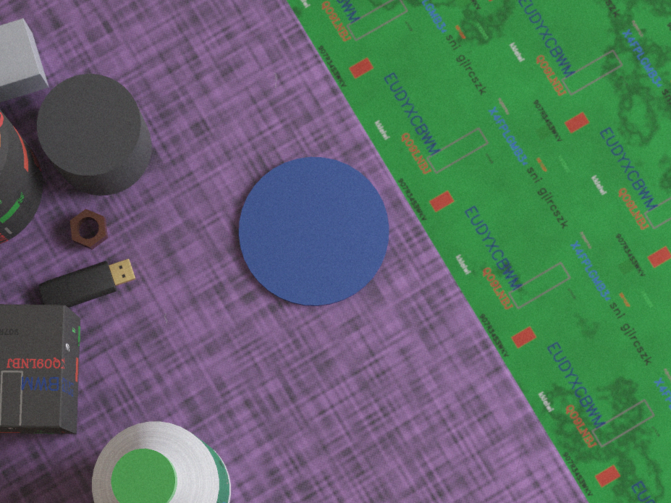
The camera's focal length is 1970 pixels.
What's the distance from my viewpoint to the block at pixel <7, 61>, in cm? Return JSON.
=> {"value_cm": 110.6}
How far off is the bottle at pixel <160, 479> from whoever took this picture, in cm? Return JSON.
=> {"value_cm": 92.4}
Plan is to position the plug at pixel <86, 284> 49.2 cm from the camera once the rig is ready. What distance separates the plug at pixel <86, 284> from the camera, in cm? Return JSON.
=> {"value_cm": 111.3}
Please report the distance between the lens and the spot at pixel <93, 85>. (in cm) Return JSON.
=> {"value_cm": 107.4}
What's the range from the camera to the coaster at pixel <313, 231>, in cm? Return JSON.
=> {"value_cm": 112.1}
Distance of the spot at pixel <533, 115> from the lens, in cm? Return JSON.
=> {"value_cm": 200.1}
